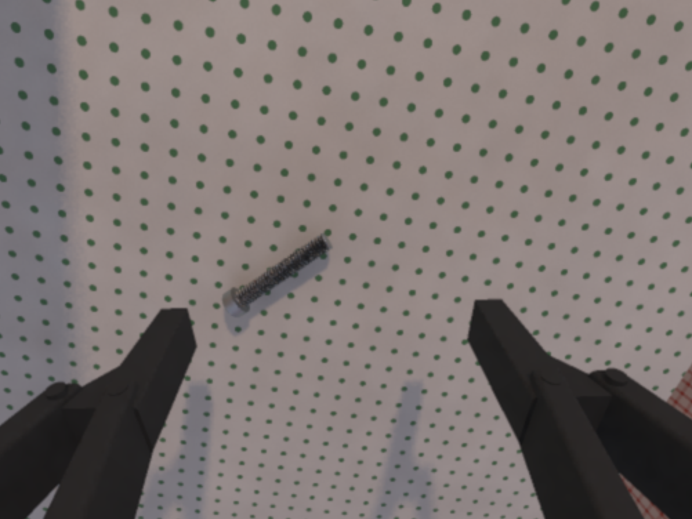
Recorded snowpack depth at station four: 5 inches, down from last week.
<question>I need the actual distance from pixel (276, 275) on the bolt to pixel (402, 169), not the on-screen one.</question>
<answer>Roughly 2.6 inches</answer>
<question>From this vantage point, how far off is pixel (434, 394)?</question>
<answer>Roughly 7.9 inches</answer>
